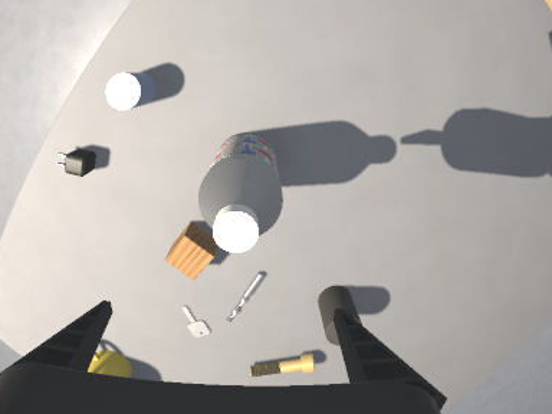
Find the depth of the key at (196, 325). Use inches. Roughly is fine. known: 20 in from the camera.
Using the given value, 20 in.
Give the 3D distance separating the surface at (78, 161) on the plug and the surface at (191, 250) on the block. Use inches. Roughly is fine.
7 in
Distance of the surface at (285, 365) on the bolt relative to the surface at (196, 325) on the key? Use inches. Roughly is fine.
I get 6 in.
